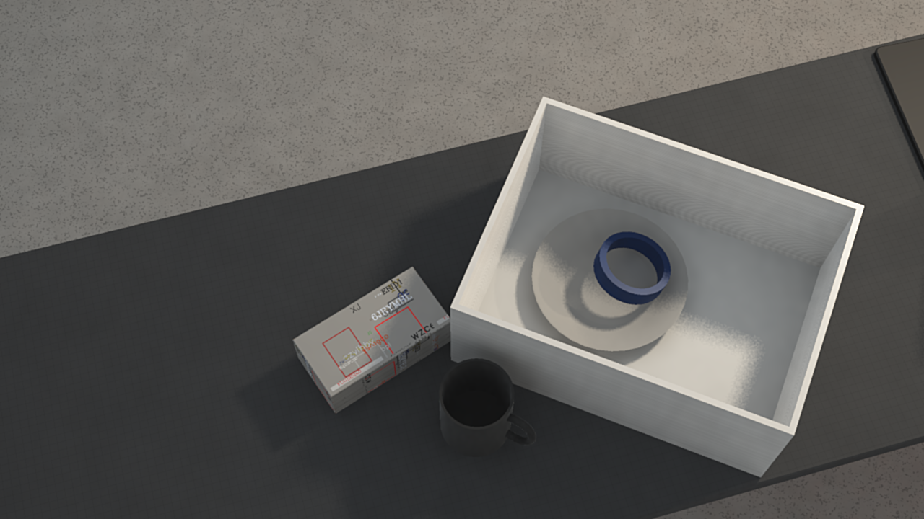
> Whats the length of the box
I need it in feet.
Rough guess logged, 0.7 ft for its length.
The overall length of the box works out to 0.6 ft.
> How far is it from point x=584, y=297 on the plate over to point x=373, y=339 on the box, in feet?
A string stretched from point x=584, y=297 on the plate to point x=373, y=339 on the box would measure 0.9 ft.
